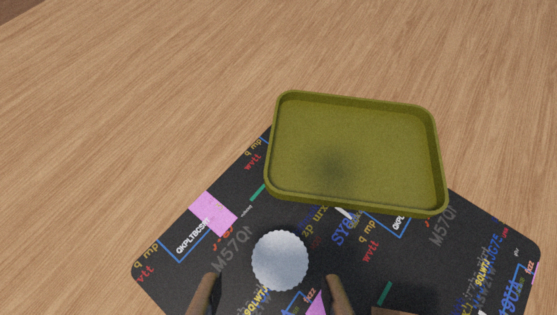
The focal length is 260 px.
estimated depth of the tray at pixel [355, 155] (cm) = 34
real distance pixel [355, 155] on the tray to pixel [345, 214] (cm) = 8.3
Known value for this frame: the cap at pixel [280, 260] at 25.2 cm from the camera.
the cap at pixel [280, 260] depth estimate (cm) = 25.2
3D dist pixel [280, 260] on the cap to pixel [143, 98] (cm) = 30.4
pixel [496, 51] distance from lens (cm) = 44.8
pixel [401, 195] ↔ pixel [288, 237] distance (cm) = 15.6
